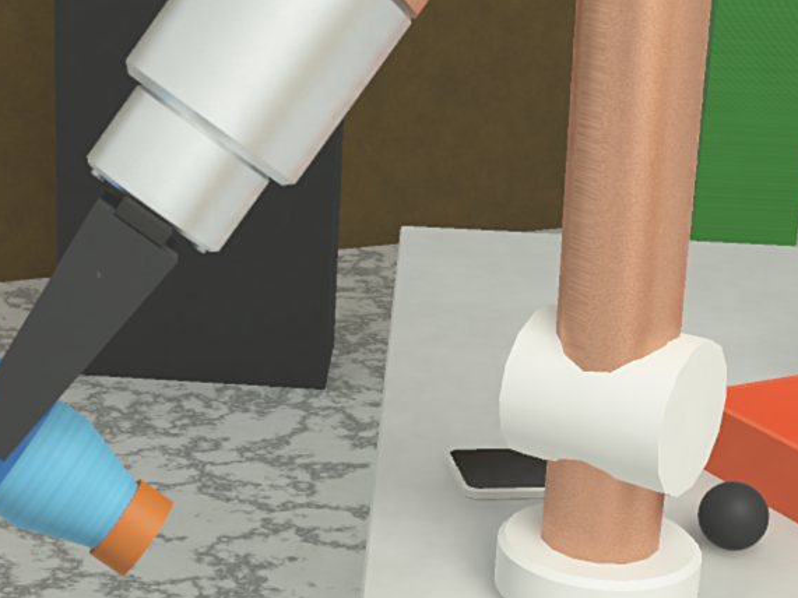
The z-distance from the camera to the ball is 105.7cm.
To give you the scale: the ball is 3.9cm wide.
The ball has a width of 3.9cm.
